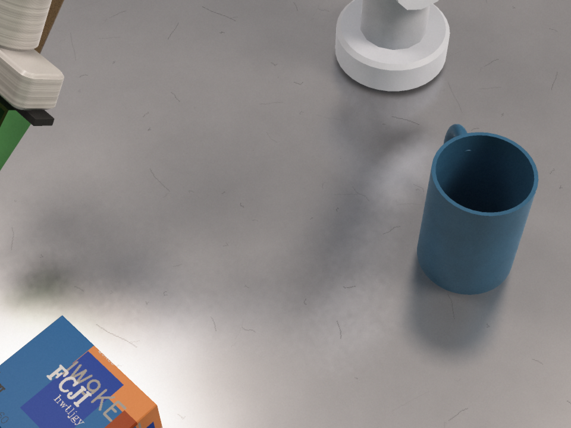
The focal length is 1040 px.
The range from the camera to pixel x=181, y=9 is 39.7 inches.
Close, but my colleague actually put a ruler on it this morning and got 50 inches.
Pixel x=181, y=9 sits 50 inches from the camera.
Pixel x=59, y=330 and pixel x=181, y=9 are 19.2 inches apart.
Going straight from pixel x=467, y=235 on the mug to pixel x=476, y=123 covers 9.7 inches.
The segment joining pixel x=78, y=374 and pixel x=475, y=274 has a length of 15.2 inches.
